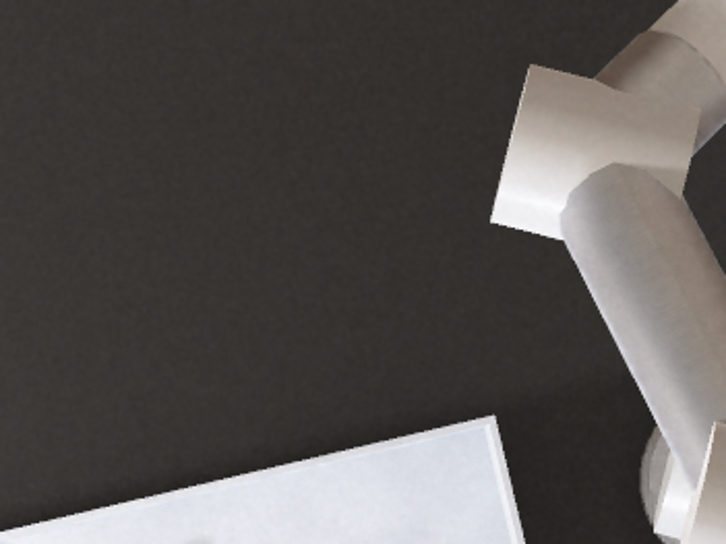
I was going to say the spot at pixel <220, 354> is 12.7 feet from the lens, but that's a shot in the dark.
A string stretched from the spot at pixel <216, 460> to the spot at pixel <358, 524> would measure 0.3 feet.
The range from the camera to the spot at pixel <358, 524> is 12.7 feet.
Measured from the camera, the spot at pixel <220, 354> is 12.8 feet away.
